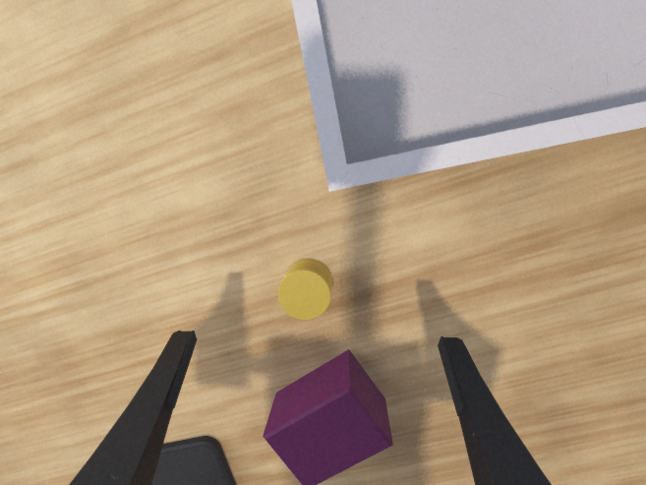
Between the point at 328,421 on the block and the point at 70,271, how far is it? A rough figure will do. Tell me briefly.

About 18 cm, straight-line.

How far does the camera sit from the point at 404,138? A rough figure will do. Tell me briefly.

Estimated at 18 cm.

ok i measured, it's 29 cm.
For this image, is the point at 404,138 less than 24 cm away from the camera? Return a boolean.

false

